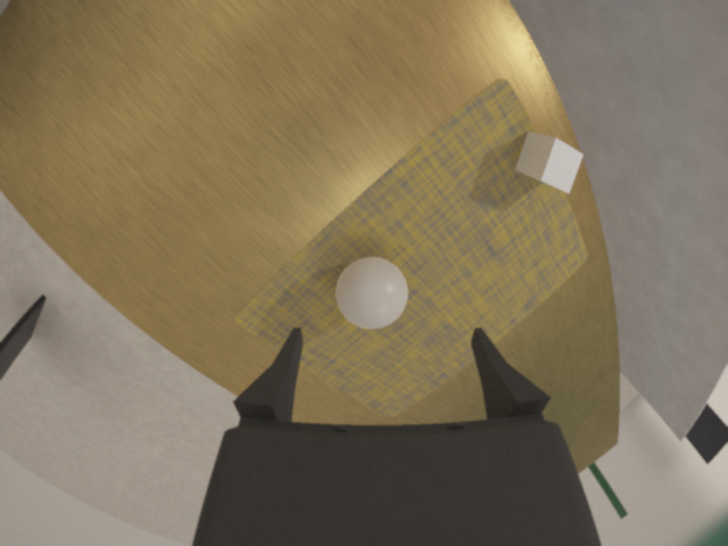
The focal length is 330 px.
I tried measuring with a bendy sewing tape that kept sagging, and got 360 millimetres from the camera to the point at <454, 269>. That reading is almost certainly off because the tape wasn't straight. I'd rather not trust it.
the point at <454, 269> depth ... 350 millimetres.
